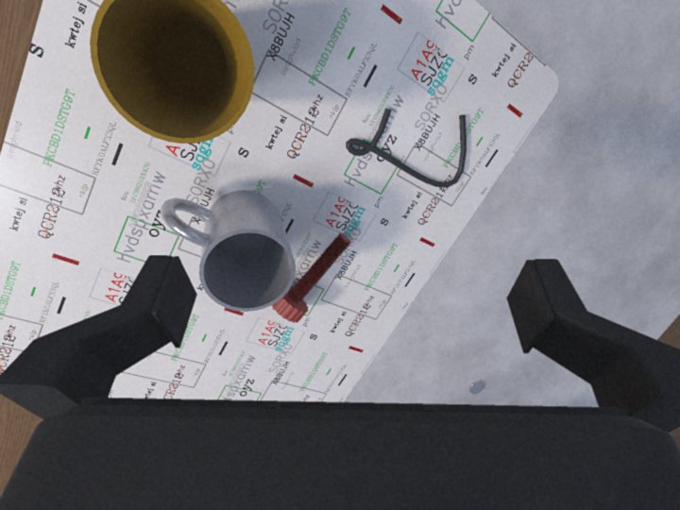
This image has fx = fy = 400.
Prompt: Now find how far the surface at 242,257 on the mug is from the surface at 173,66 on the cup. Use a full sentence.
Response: Measured in 3D, the distance from the surface at 173,66 on the cup to the surface at 242,257 on the mug is 16.7 centimetres.

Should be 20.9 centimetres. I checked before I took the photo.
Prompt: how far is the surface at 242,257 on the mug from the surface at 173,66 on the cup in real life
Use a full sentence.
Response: As the crow flies, the surface at 173,66 on the cup to the surface at 242,257 on the mug is 20.9 centimetres.

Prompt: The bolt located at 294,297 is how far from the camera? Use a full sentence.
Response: The camera depth at the bolt located at 294,297 is 48.4 centimetres.

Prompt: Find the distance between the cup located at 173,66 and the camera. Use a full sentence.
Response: The cup located at 173,66 is at a depth of 36.8 centimetres.

